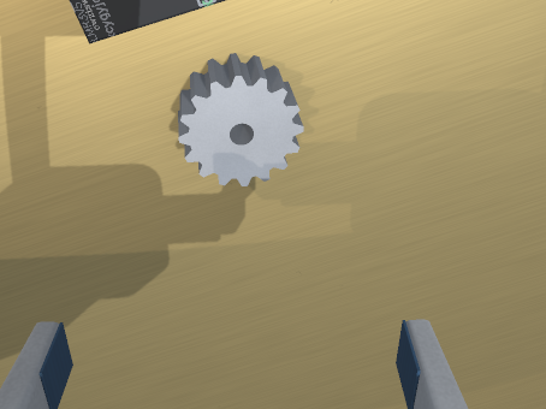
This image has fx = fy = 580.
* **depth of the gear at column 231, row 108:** 0.22 m
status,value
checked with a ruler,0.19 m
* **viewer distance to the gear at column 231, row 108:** 0.19 m
